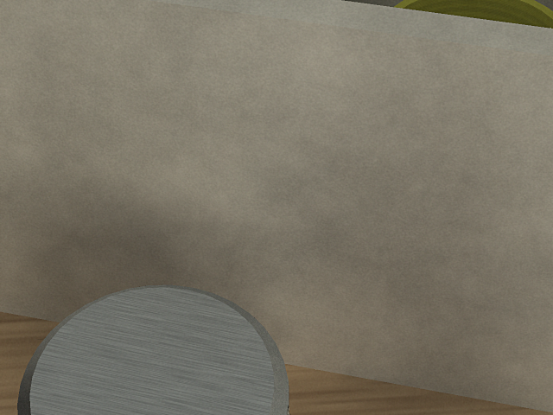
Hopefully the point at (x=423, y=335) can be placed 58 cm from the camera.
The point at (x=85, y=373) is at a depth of 32.9 cm.
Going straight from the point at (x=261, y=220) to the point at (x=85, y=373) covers 9.5 cm.
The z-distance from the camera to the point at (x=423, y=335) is 42.8 cm.
